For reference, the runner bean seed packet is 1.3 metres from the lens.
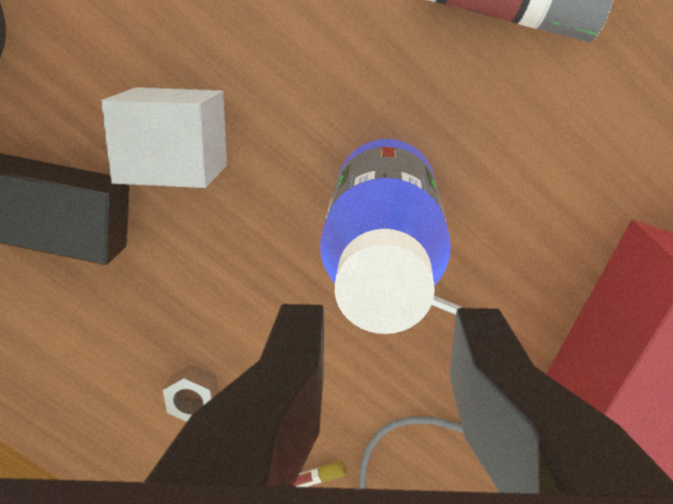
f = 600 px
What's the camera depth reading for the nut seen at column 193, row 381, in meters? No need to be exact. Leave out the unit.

0.32

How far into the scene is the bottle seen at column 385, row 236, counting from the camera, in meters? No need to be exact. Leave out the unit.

0.18

